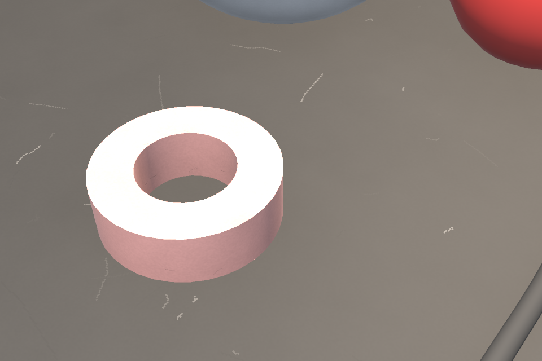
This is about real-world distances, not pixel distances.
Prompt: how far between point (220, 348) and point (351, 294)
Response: 41 millimeters

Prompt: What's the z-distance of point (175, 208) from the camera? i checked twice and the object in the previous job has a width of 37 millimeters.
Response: 196 millimeters

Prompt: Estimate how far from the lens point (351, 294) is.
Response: 197 millimeters

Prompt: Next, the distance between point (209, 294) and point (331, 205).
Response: 52 millimeters

